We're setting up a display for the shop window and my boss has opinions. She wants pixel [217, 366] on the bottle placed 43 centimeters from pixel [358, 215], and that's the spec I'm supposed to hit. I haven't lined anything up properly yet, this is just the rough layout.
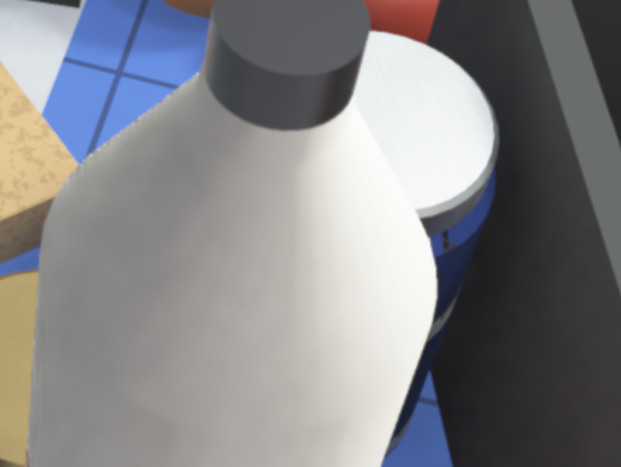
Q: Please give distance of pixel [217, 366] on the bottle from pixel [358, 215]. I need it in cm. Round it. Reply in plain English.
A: From pixel [217, 366] on the bottle to pixel [358, 215] it is 4 centimeters.
